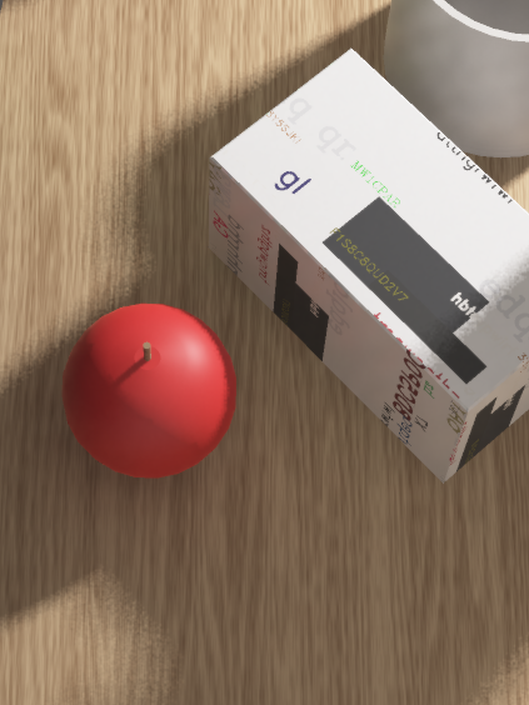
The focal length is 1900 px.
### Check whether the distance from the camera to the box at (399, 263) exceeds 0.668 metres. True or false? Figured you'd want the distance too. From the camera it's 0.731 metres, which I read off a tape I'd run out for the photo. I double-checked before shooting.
true

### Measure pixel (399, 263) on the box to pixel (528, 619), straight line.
0.152 metres

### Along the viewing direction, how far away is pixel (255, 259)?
0.781 metres

